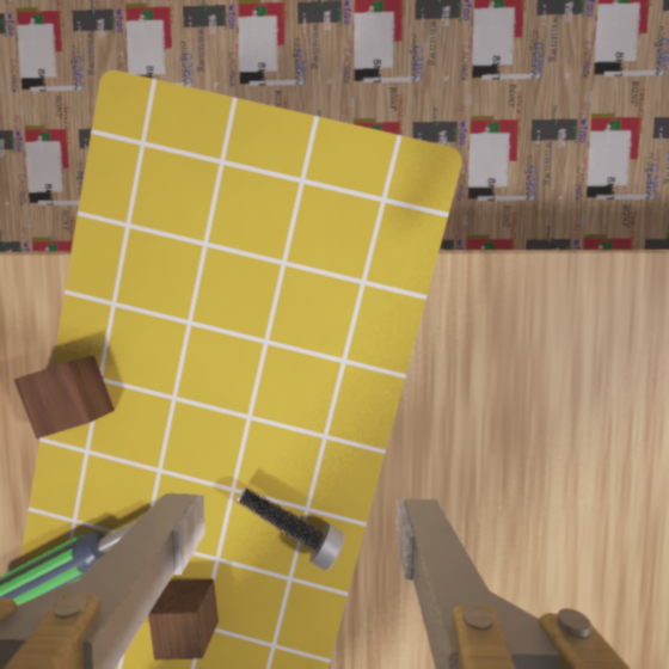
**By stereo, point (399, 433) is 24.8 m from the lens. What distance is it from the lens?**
It looks closer to 24.8 centimeters, so I'd double-check that 24.8 m.

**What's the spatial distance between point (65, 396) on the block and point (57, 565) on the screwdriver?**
10.1 centimeters

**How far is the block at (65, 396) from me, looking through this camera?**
23.3 centimeters

